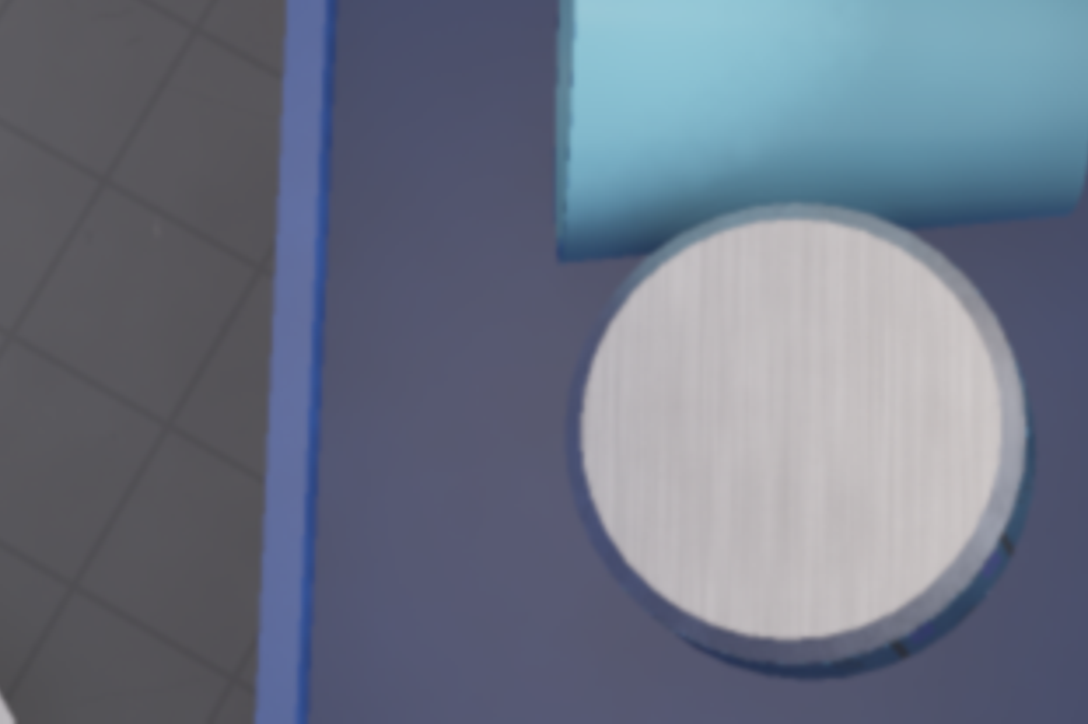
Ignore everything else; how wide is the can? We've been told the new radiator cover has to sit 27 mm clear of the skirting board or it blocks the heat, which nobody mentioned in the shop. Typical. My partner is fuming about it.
Edge to edge, the can spans 87 mm.
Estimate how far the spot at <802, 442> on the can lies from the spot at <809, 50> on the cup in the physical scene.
The vector from the spot at <809, 50> on the cup to the spot at <802, 442> on the can has a length of 73 mm.
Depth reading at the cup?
The camera sees the cup at a depth of 771 mm.
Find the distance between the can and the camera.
The can sits 752 mm from the camera.
